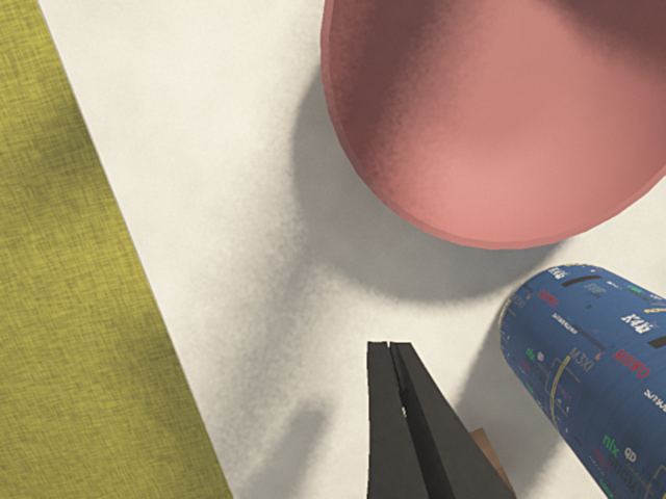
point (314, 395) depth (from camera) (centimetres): 21.5
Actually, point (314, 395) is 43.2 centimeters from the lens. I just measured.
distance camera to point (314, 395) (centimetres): 43.2
